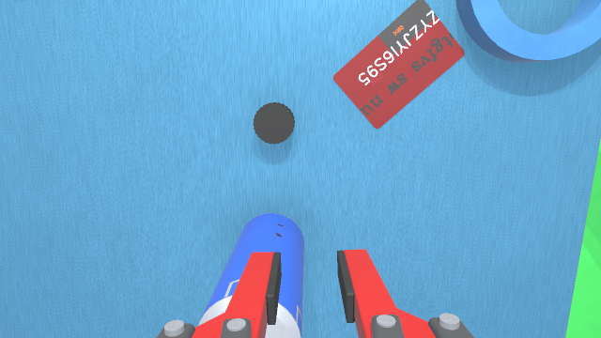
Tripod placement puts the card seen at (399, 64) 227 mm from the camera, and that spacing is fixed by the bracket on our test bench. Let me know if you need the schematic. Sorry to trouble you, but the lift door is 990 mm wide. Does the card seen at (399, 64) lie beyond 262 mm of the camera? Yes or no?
No.
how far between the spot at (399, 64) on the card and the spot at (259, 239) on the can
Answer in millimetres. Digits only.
131
